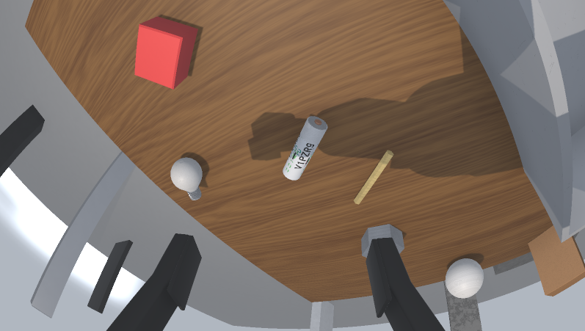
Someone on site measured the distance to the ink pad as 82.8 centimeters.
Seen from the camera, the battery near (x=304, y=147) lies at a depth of 16.7 centimeters.
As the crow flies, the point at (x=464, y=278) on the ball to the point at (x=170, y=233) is 238.6 centimeters.
